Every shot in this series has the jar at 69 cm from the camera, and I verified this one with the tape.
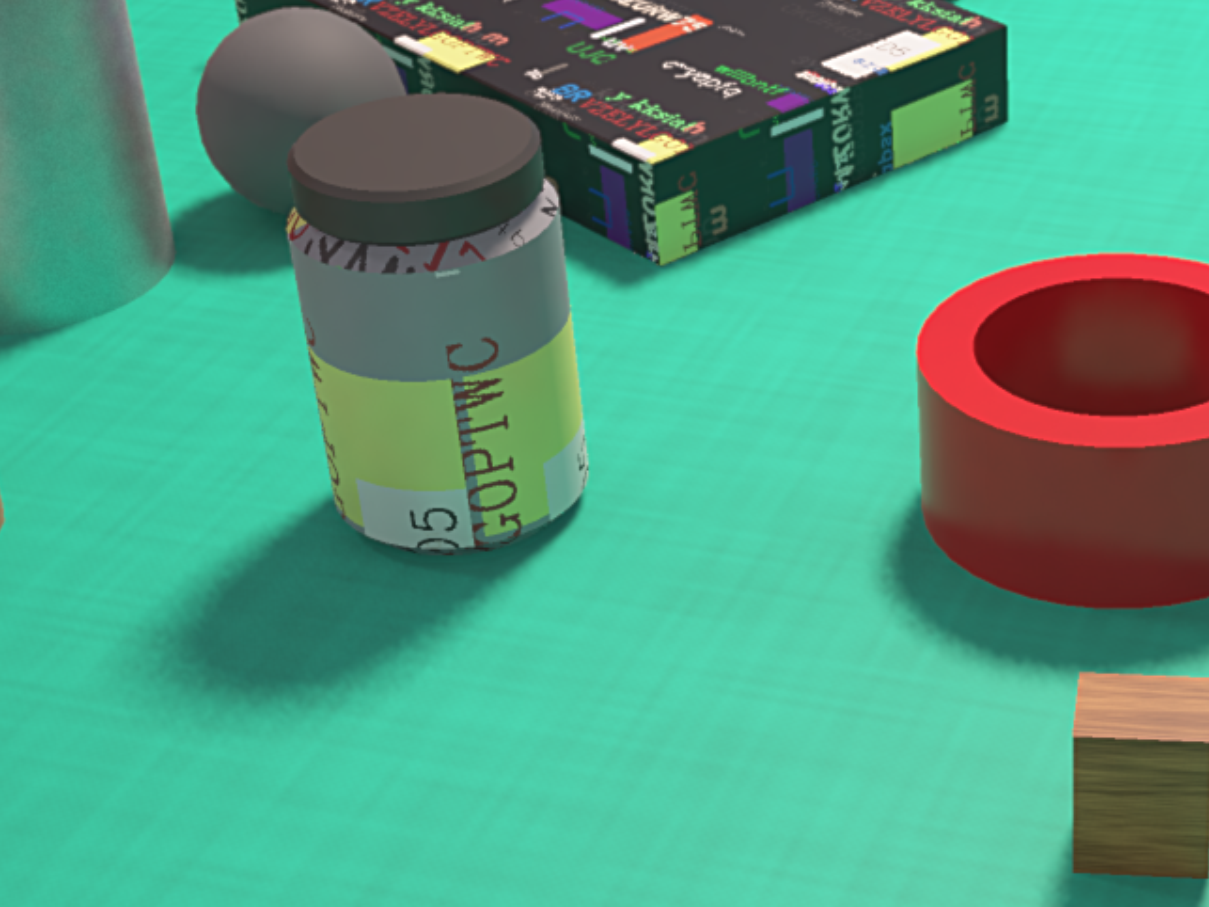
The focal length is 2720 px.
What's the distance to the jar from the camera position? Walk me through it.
Distance from the camera = 69.0 cm, as given
There's nothing to calculate: the depth is 69.0 cm.
